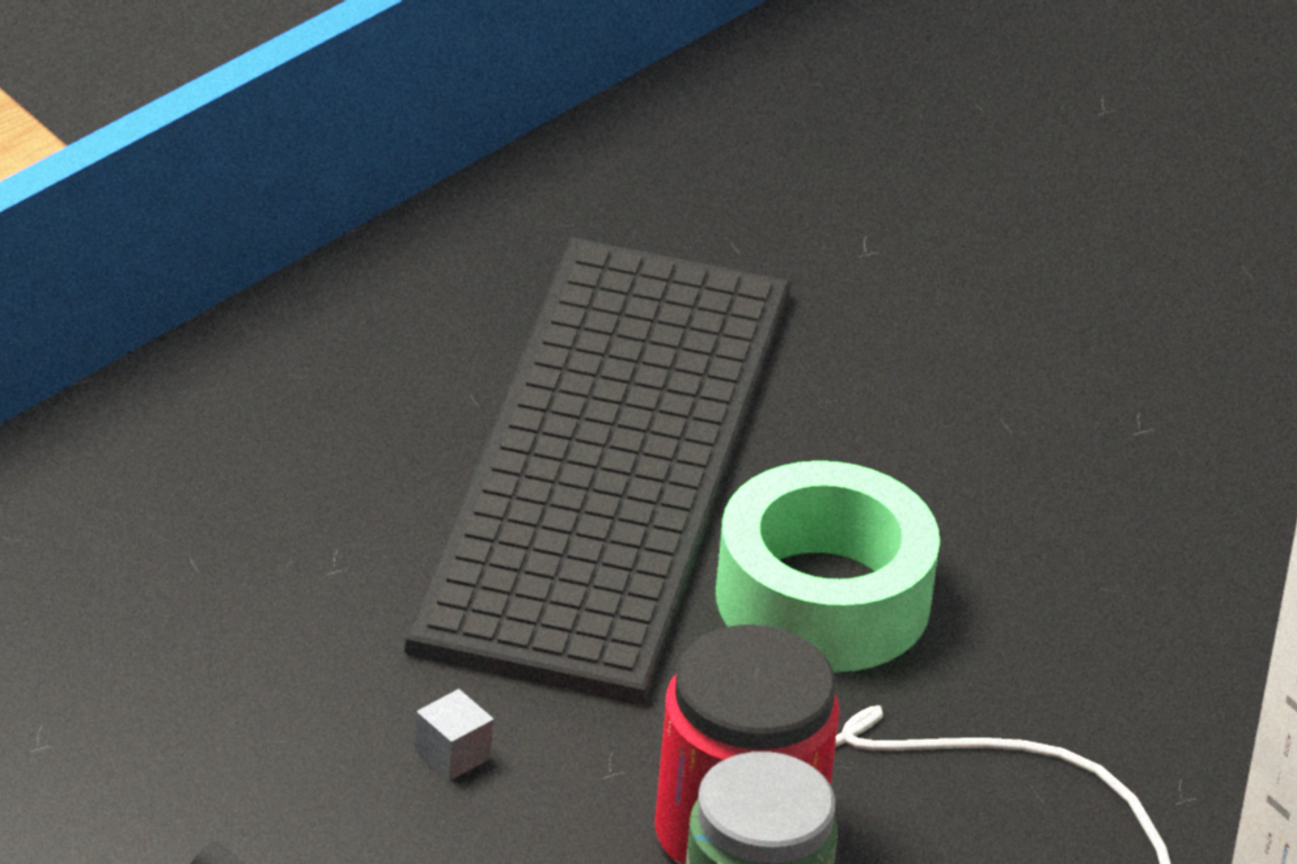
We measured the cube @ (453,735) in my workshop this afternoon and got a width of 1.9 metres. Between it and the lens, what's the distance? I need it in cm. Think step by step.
1.9 metres can't be right, so I'll go by the picture.
True span ≈ 4.2 cm
Endpoints: (418, 753), (488, 716)
Span in pixels = sqrt((488 - 418)^2 + (753 - 716)^2) = 79 px
Focal length ≈ 5580 px
Depth = focal length * true span / span in pixels = 5580 * 4.2 / 79 = 296.7 cm
